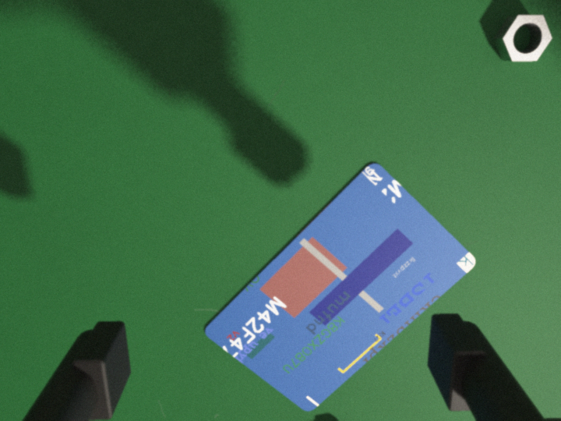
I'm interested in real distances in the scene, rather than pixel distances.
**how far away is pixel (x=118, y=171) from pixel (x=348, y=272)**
85 mm

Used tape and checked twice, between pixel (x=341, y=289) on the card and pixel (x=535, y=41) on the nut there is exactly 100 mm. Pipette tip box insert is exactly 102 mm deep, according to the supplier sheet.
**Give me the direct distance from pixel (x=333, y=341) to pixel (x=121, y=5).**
132 mm

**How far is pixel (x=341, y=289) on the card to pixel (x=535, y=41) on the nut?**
100 mm

